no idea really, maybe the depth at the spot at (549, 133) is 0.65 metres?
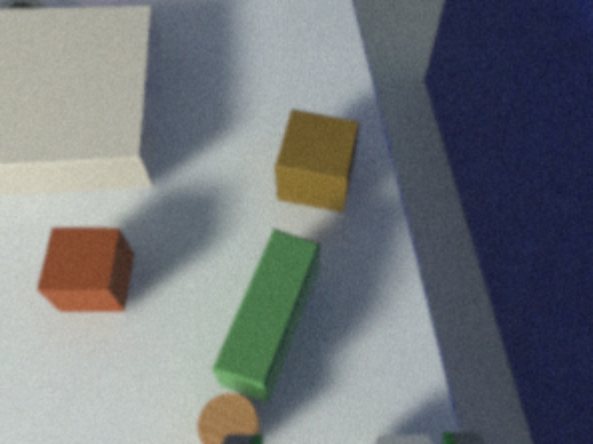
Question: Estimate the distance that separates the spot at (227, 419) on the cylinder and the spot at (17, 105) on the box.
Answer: 0.208 metres or so.

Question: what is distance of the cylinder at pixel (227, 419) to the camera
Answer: Looks like 0.293 metres.

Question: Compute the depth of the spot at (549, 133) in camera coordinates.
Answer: The camera is 0.792 metres from the spot at (549, 133).

